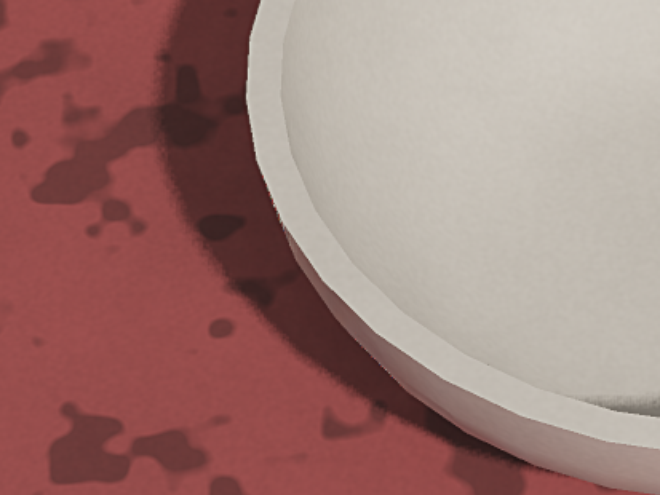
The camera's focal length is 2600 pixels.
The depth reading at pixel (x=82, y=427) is 24.2 cm.
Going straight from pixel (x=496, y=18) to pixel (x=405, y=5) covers 1.1 cm.
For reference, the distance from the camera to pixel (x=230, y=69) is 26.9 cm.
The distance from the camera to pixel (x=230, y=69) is 26.9 cm.
